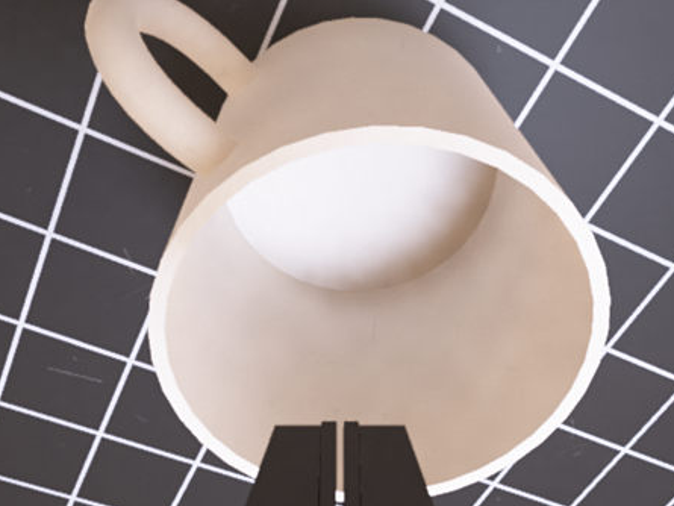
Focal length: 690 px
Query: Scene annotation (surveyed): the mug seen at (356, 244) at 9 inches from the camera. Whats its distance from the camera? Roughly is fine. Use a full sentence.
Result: Measured from the camera, the mug seen at (356, 244) is 9 inches away.
